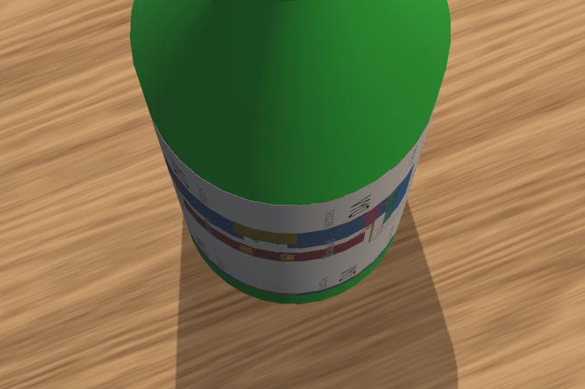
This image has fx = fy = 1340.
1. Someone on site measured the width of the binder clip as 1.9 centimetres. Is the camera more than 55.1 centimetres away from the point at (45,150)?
no
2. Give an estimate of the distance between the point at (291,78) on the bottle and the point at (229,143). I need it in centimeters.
2.4 centimetres
